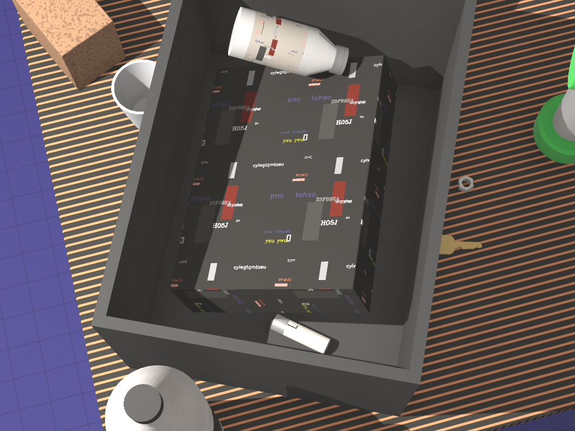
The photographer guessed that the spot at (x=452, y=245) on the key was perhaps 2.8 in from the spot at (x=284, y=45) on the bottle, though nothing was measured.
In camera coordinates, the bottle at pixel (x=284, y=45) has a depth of 43.3 in.
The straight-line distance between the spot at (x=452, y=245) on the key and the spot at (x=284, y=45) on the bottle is 12 in.
